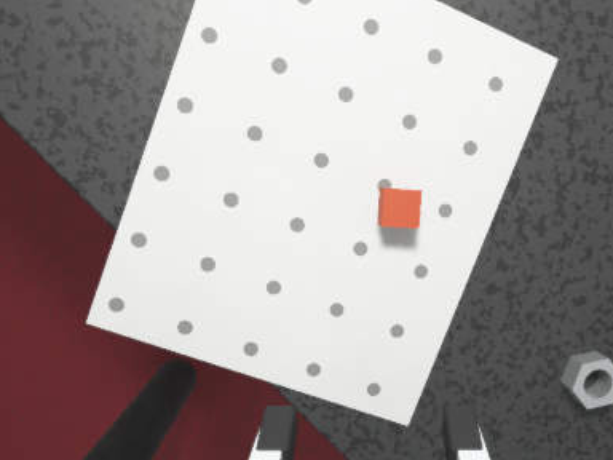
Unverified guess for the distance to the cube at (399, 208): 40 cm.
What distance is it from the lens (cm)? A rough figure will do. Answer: 36
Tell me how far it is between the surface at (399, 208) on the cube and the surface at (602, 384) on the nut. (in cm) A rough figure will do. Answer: 23
